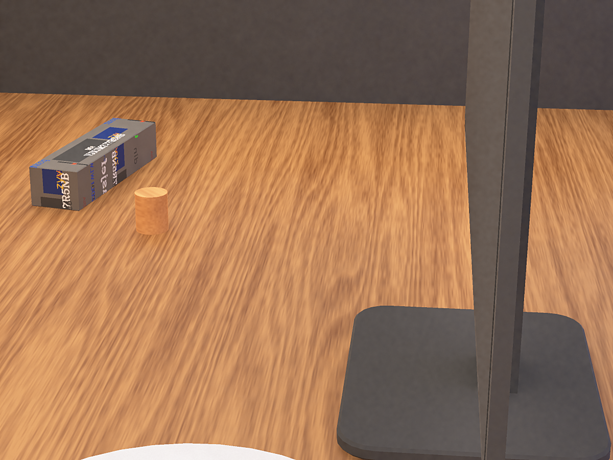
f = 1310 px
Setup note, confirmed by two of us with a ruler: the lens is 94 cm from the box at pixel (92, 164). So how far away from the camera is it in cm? 94 cm
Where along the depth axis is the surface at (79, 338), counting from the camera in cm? 73 cm
